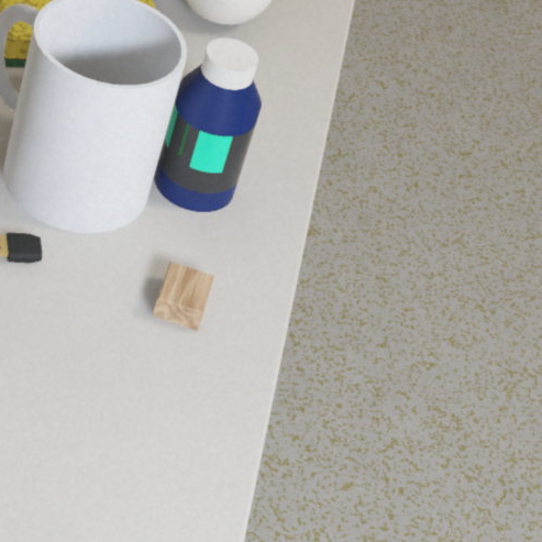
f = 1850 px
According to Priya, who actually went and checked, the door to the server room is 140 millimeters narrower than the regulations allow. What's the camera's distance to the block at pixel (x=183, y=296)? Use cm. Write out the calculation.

Actual span ≈ 2.5 cm
Edge pixels: (160, 288), (205, 303)
Span in pixels = √((205 - 160)² + (303 - 288)²) = 47 px
Distance from the camera = focal length × actual span / span in pixels = 1850 × 2.5 / 47 = 98.4 cm
